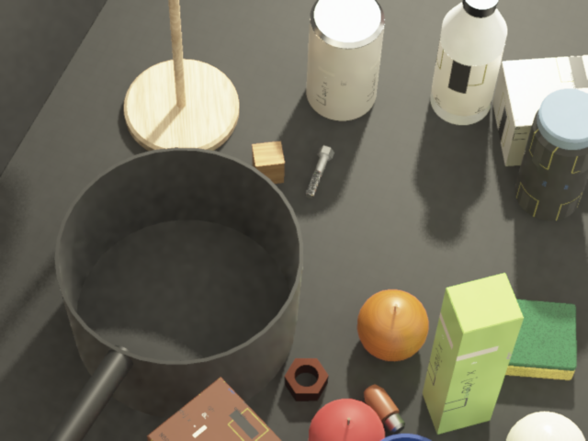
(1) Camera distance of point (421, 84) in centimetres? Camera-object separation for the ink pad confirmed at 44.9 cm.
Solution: 149.2
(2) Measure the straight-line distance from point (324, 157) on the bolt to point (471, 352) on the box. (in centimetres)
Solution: 31.8
